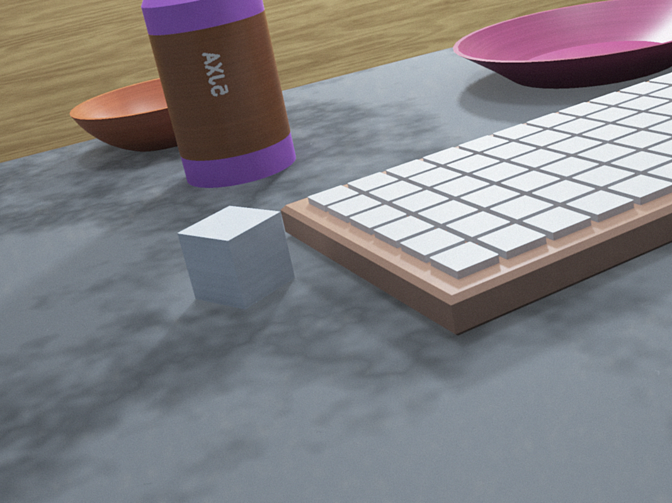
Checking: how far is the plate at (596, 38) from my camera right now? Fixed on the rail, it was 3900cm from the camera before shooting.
Roughly 60.6cm. The 3900cm figure must have the wrong number or unit.
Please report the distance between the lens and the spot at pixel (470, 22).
105.1cm.
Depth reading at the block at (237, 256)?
31.9cm.
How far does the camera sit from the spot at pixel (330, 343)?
28.9cm.
